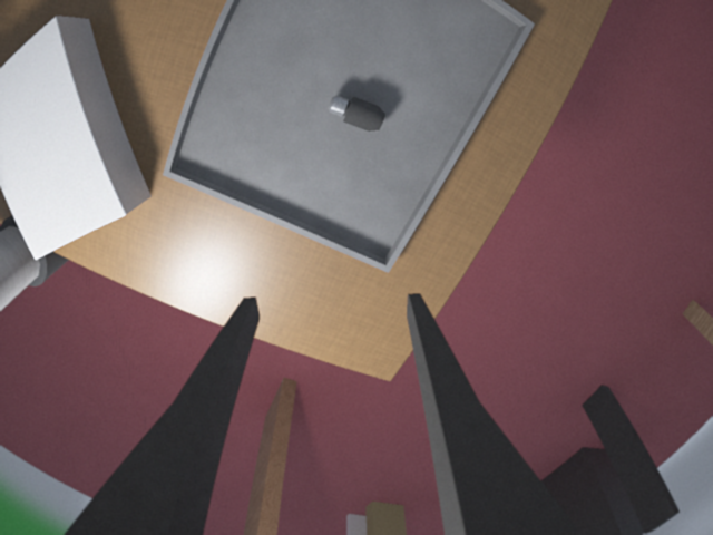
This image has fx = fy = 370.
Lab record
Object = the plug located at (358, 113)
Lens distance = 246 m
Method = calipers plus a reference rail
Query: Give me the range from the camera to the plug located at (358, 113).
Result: I think there's been a mix-up: it looks like 246 mm, not 246 m.
